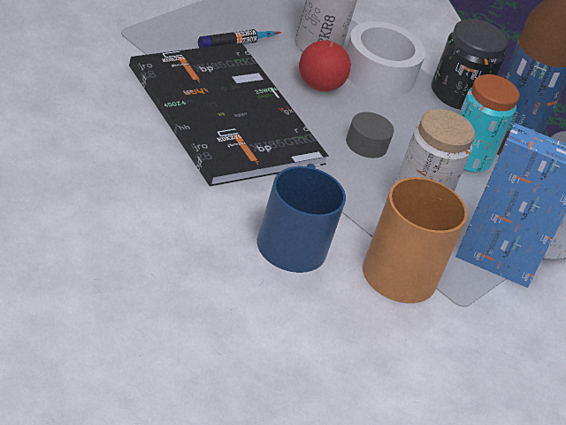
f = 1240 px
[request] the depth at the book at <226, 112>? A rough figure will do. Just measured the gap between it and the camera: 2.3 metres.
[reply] 2.3 metres
